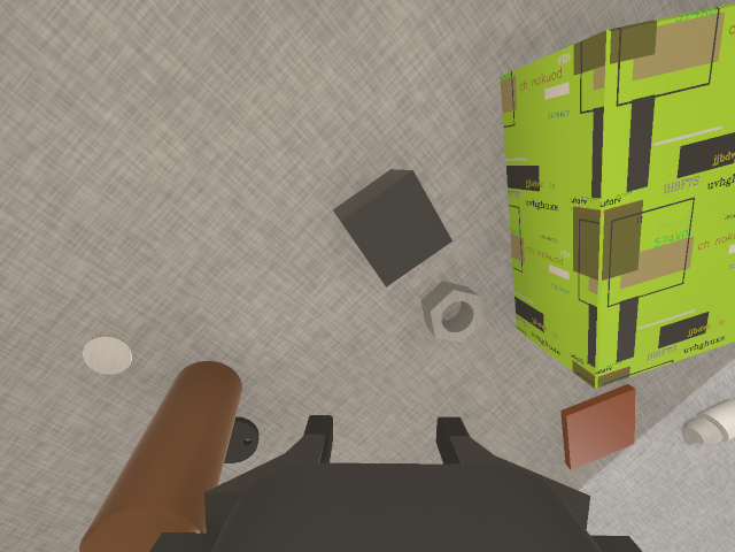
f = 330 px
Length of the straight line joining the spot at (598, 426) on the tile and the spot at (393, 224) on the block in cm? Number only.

20.9

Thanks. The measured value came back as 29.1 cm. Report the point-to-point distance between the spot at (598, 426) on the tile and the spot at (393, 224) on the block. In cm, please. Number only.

29.1

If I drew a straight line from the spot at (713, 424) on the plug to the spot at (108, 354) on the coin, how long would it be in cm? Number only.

51.3

